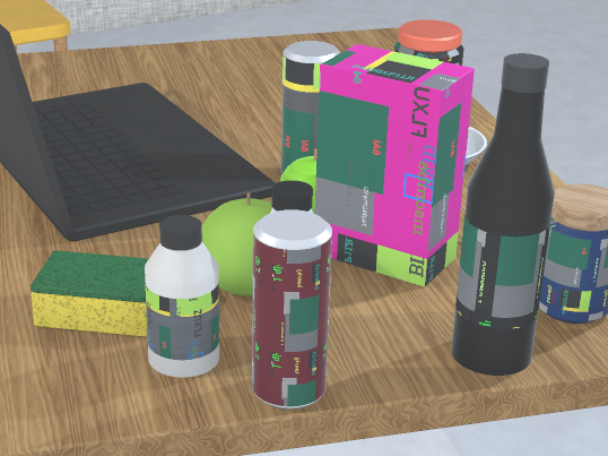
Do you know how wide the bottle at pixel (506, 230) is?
Around 58 millimeters, I'd say.

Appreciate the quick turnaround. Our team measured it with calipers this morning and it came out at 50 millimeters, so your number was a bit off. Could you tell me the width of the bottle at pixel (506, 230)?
50 millimeters wide.

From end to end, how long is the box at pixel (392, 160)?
It's 157 millimeters long.

